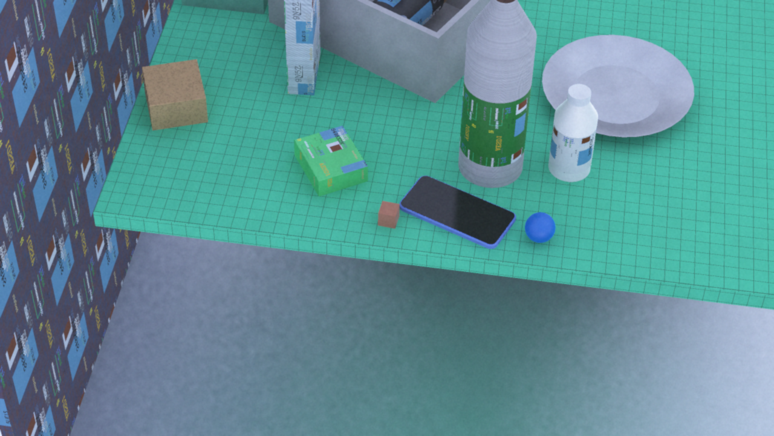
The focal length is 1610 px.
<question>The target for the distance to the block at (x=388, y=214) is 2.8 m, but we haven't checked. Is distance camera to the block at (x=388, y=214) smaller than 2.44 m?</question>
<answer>Yes.</answer>
